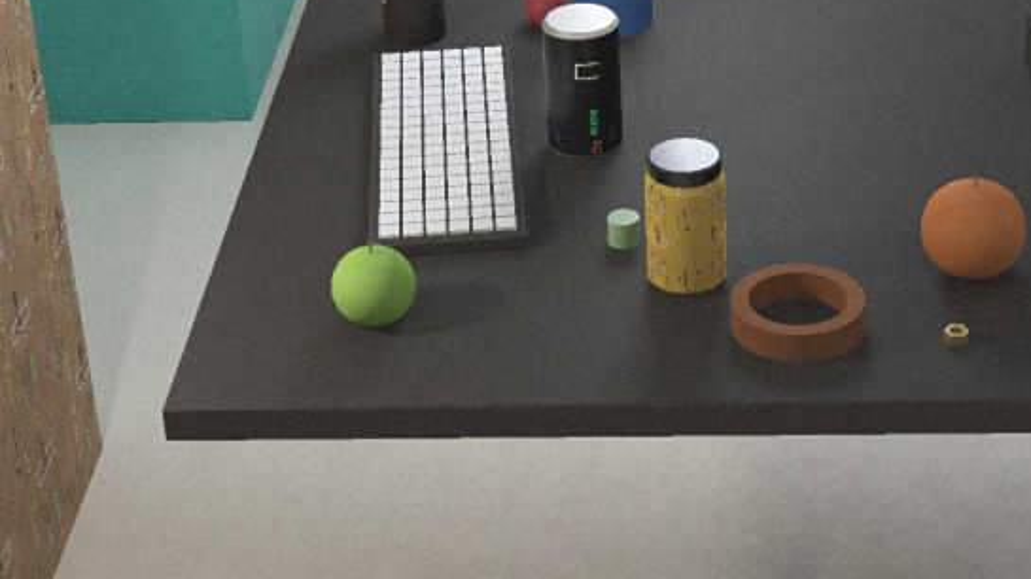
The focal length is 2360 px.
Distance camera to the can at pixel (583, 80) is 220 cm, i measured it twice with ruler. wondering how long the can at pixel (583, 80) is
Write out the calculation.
Depth = 220.0 cm (your figure)
Edges: (578, 4), (587, 157)
Apparent size = √((587 - 578)² + (157 - 4)²) = 153 px
Actual size = depth · apparent size / focal length = 220.0 · 153 / 2360 = 14.3 cm
